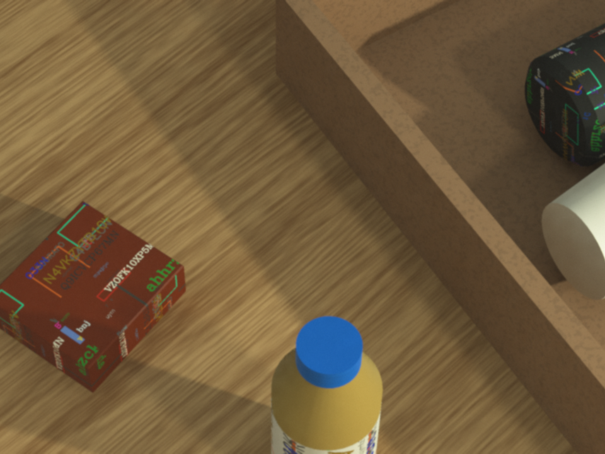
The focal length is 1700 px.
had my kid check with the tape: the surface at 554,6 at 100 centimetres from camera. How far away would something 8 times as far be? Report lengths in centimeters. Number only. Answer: 800
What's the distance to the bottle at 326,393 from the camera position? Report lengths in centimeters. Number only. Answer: 73.5
